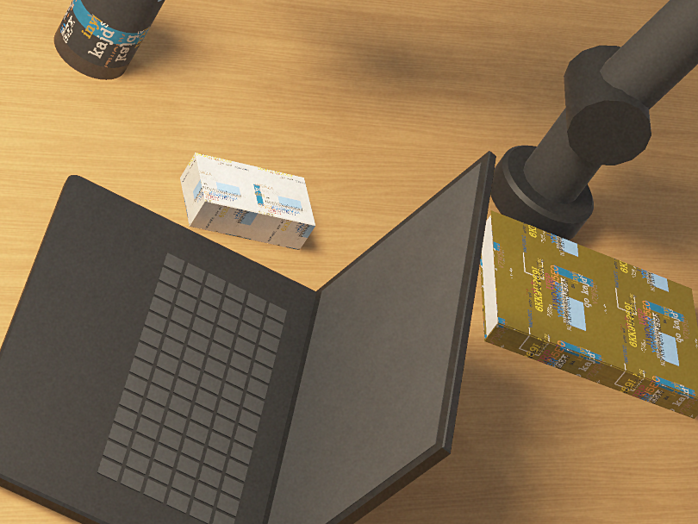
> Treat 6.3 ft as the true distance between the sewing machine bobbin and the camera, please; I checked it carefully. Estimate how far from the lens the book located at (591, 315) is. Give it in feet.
7.1 ft
